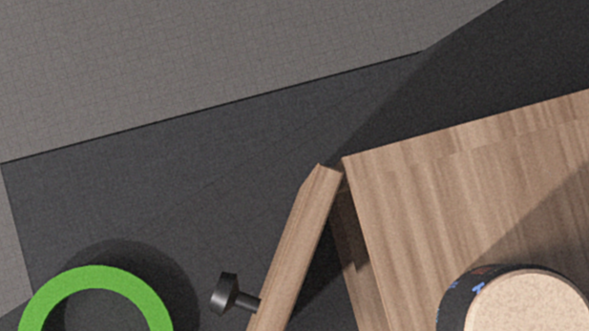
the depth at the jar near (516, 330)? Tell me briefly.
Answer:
Close to 89 centimetres.
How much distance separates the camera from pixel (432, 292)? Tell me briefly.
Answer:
Roughly 101.9 centimetres from the viewpoint.
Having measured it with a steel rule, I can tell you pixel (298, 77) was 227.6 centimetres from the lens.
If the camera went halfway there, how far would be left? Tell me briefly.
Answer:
That would be 113.8 centimetres.
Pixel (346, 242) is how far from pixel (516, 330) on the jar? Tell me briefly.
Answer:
47.3 centimetres
